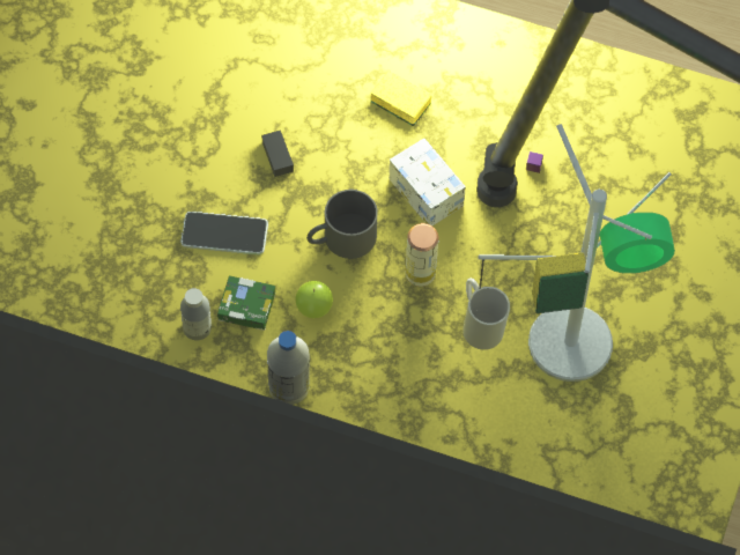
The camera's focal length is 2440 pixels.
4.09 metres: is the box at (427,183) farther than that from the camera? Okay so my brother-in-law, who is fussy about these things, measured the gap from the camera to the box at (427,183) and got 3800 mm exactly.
No.

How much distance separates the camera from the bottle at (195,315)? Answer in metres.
3.66 metres.

